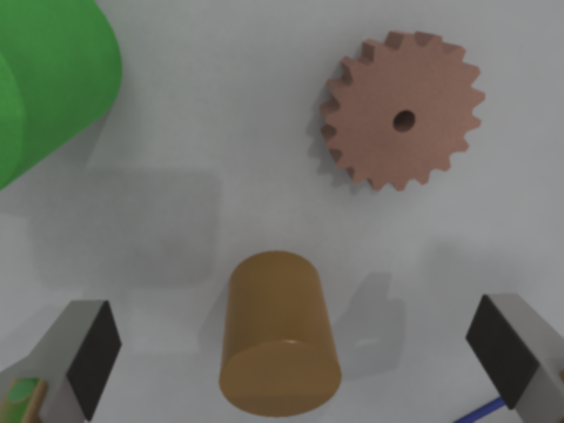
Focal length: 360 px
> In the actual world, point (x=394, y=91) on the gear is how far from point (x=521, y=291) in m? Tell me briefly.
My estimate is 0.129 metres.
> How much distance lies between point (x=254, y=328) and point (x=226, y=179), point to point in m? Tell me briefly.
That's roughly 0.055 metres.
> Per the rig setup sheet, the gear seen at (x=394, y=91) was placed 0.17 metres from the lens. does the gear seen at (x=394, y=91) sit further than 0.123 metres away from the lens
Yes.
